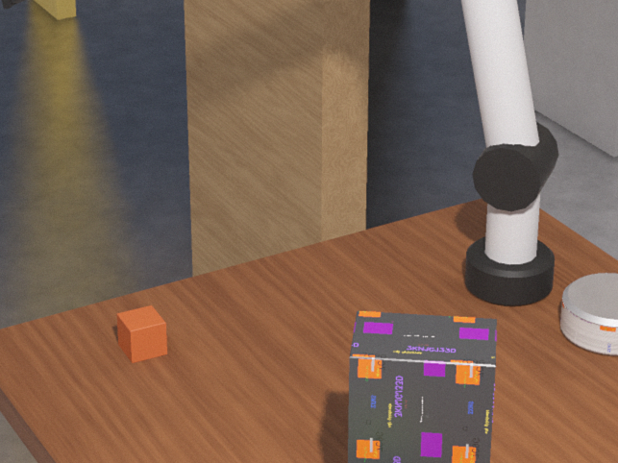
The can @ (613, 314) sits 143.6 cm from the camera.
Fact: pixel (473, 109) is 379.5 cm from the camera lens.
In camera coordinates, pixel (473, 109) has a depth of 379.5 cm.
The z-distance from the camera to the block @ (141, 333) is 142.4 cm.
